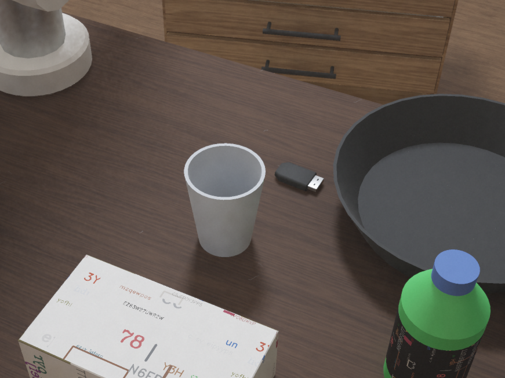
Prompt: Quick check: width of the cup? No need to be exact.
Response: Somewhere near 6 cm.

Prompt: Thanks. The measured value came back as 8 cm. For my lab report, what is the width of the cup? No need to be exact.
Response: The stated value is 8 cm.

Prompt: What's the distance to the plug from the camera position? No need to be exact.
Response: Depth: 104 cm.

